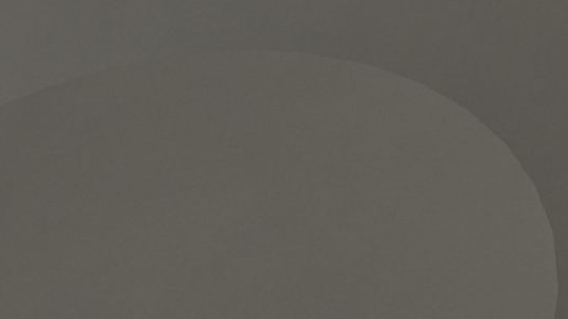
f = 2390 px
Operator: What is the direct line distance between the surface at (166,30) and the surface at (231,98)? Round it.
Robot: ~2cm
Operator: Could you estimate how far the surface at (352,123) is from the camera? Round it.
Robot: The depth is 34cm.
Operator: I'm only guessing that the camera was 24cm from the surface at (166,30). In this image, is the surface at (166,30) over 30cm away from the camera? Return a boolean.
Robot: True
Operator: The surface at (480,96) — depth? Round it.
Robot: Somewhere near 33cm.
